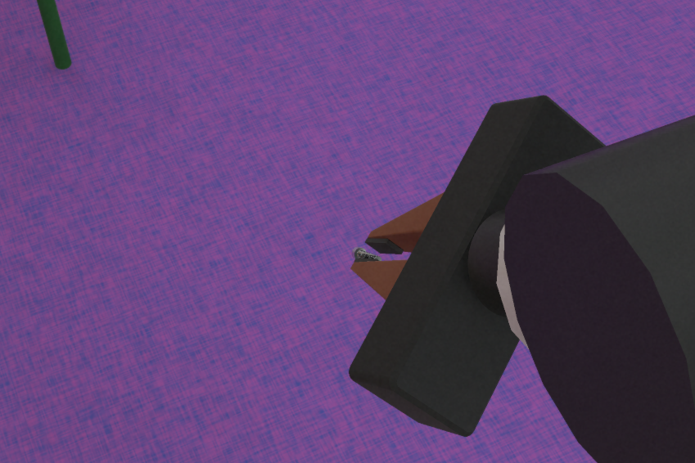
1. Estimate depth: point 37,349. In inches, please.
about 62 inches
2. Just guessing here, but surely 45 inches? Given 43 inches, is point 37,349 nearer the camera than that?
no
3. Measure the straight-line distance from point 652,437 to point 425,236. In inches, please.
about 6 inches
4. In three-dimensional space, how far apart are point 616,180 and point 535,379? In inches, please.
about 51 inches
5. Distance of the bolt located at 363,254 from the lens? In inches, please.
about 20 inches
